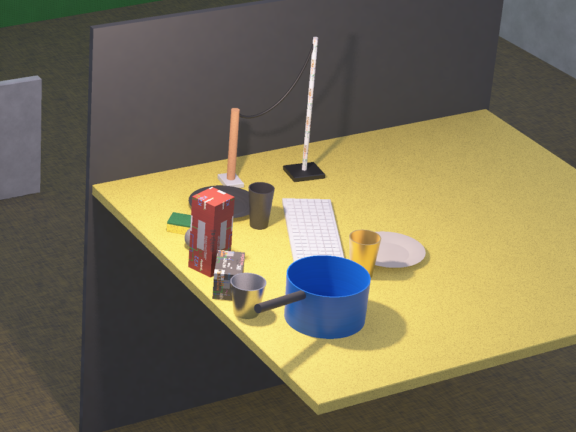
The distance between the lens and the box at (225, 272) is 454 cm.
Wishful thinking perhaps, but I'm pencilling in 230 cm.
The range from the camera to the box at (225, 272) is 454 cm.
